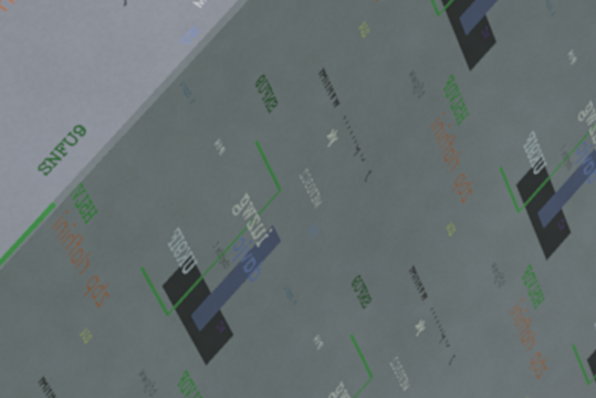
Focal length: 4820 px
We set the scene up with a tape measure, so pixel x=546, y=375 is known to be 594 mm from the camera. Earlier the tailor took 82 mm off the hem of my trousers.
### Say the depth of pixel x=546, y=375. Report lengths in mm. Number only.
594

